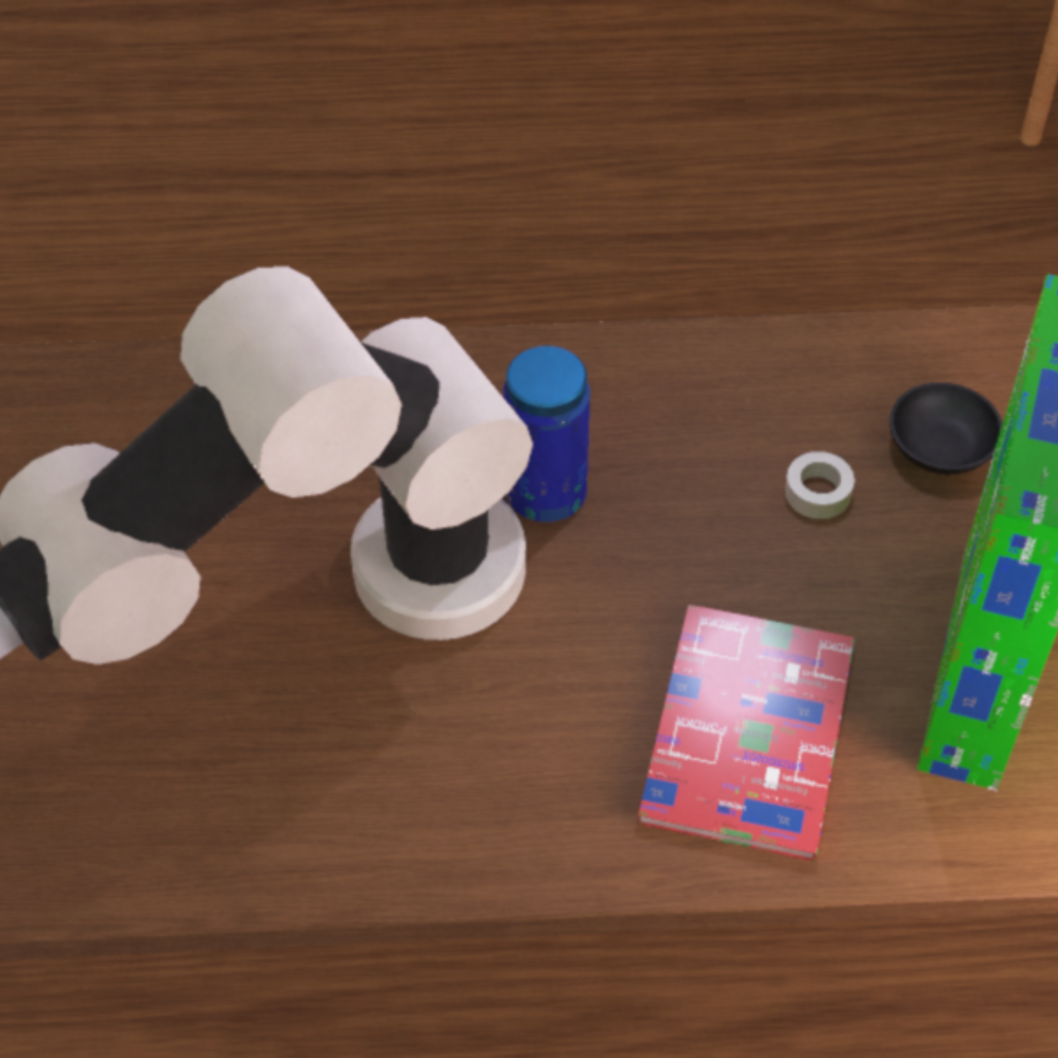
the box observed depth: 115 centimeters
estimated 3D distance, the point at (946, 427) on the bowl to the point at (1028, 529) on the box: 43 centimeters
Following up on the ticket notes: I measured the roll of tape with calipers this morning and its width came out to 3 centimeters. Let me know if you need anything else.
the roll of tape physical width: 3 centimeters
